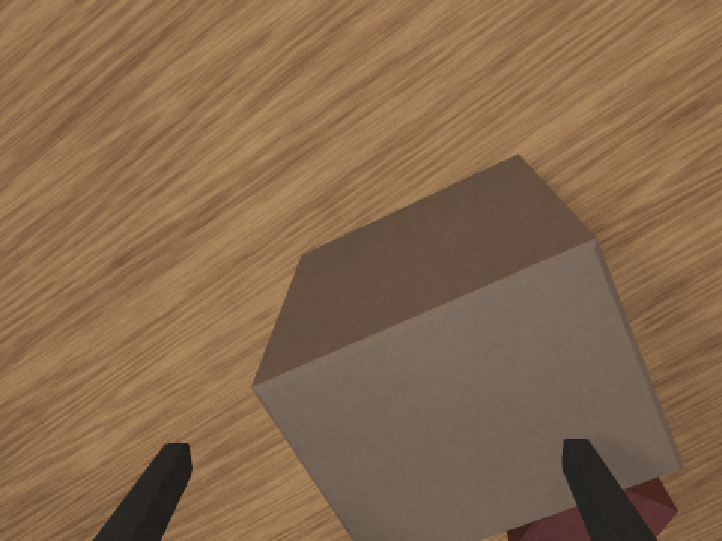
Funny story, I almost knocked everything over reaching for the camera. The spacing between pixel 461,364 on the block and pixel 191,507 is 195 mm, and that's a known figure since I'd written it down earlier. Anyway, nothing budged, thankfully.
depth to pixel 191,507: 289 mm.
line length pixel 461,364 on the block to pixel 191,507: 195 mm.
